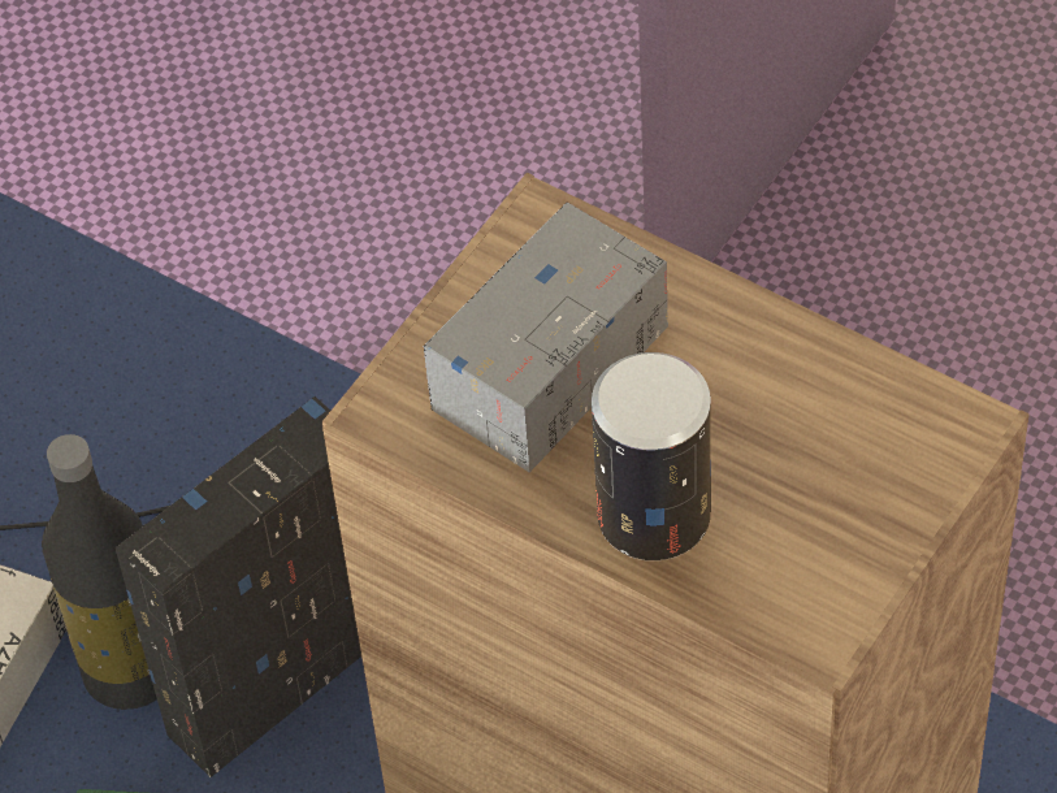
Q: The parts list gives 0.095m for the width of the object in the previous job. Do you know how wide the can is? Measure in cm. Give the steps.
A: Depth: about 185.2 cm
Opposite edges: (594, 456), (710, 456)
Size in the image = 710 - 594 = 116 px
Focal length: about 3330 px
True size = depth * size in the image / focal length = 185.2 * 116 / 3330 = 6.5 cm
